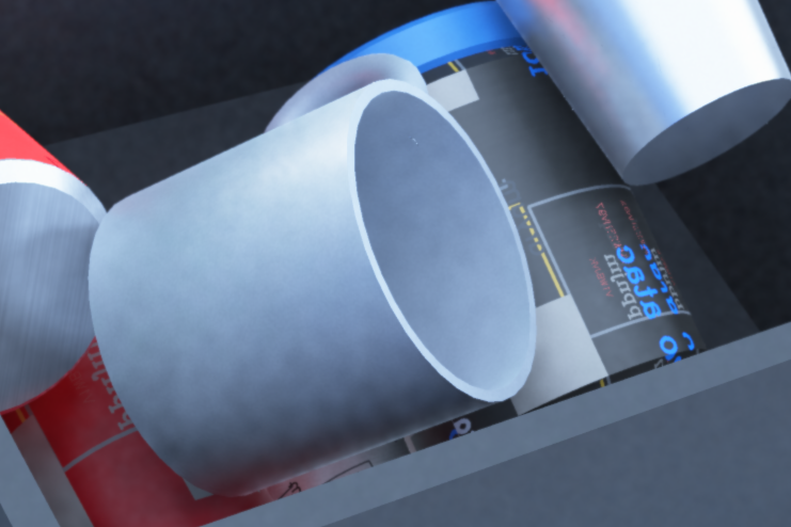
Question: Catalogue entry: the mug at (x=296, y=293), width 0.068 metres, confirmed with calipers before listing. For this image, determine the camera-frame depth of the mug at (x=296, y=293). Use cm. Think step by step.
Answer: True size ≈ 6.8 cm (from the question)
Edges: (251, 140), (367, 450)
Size in the image = √((367 - 251)² + (450 - 140)²) = 331 px
Focal length ≈ 2320 px
Distance = focal length × true size / size in the image = 2320 × 6.8 / 331 = 47.7 cm
